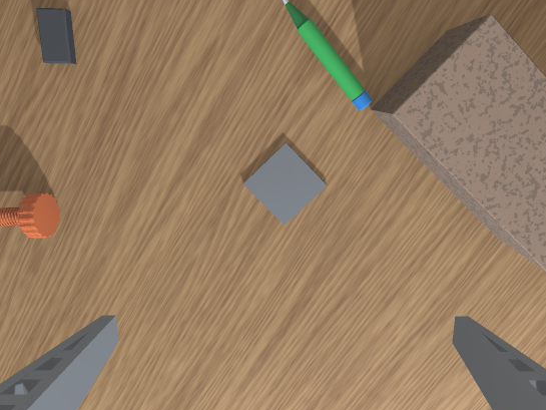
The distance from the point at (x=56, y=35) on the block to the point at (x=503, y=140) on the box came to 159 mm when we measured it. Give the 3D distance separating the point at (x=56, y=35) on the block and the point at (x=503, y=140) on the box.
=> I get 159 mm.
